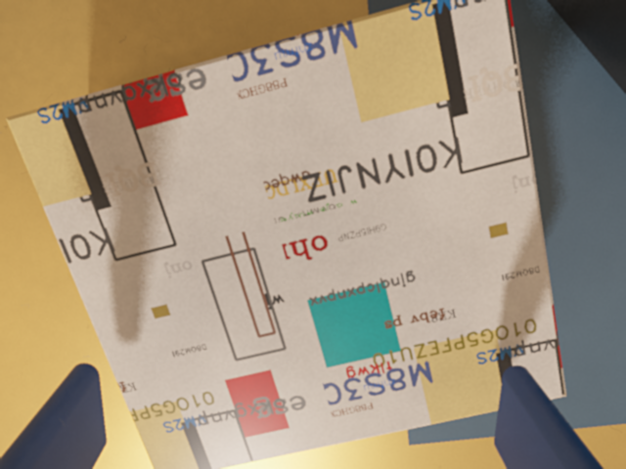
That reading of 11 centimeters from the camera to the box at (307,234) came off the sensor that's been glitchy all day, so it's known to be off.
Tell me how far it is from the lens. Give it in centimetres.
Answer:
Roughly 11.8 centimeters.
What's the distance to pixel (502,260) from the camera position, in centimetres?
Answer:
Roughly 11.9 centimeters.
